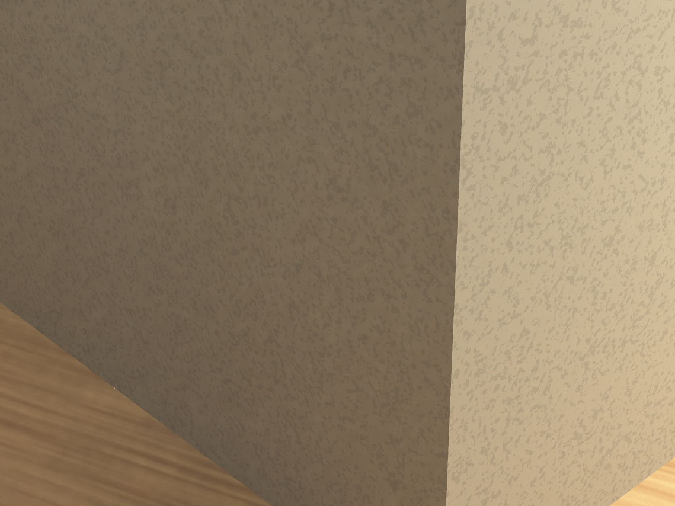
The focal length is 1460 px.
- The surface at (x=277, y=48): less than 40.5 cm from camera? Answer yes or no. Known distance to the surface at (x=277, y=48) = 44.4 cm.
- No
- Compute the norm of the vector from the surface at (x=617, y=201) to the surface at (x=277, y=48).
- It comes to 11.9 cm.
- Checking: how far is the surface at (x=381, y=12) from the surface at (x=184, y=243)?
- I get 15.6 cm.
